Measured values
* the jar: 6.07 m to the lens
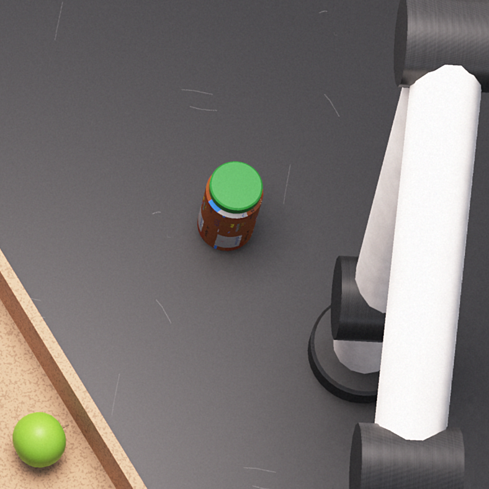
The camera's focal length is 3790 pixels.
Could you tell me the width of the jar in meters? approximately 0.09 m
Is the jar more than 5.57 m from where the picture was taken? yes
